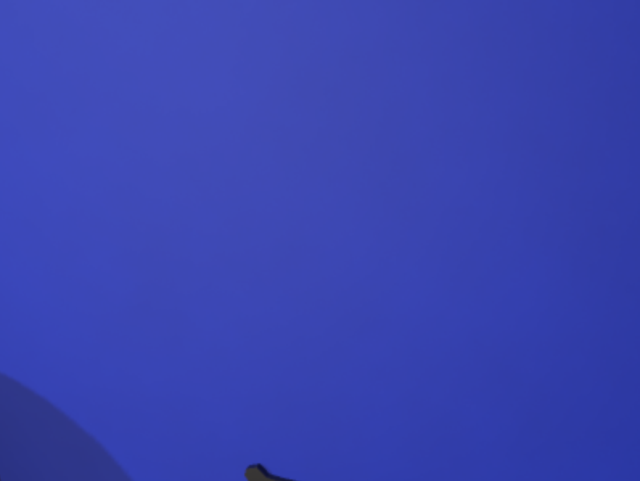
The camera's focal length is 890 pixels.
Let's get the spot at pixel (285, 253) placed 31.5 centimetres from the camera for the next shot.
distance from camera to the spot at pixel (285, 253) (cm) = 23.6
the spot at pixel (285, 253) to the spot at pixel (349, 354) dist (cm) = 3.2
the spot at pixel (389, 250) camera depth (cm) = 22.6
